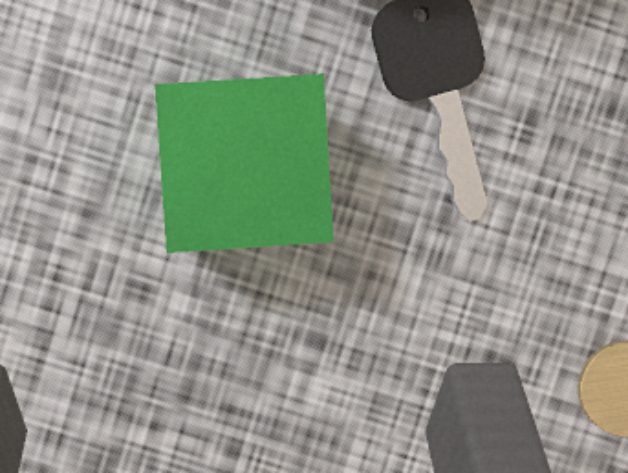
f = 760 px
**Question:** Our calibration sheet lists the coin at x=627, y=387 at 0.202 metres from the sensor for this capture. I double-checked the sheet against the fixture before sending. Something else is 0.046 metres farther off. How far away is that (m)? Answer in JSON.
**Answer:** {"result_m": 0.248}

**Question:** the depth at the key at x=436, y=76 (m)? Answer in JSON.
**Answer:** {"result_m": 0.188}

